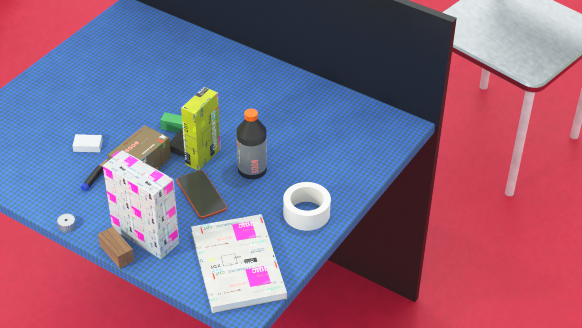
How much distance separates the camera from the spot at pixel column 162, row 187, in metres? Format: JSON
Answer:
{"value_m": 2.26}
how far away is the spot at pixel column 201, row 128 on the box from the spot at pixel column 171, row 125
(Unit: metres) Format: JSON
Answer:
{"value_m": 0.18}
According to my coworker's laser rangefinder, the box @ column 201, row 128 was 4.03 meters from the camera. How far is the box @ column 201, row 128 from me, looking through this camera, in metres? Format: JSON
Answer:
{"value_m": 4.03}
